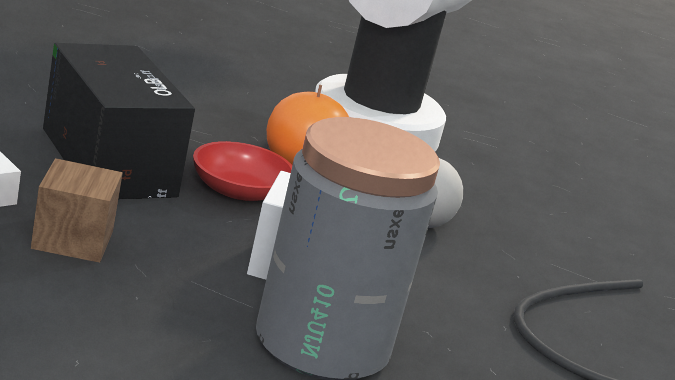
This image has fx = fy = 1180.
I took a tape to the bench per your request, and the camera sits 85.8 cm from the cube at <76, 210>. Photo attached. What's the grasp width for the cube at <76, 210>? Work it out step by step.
Depth: about 85.8 cm, as given
Opposite edges: (36, 202), (114, 217)
Apparent span = sqrt((114 - 36)^2 + (217 - 202)^2) = 79 px
True span = depth * apparent span / focal length = 85.8 * 79 / 1180 = 5.7 cm
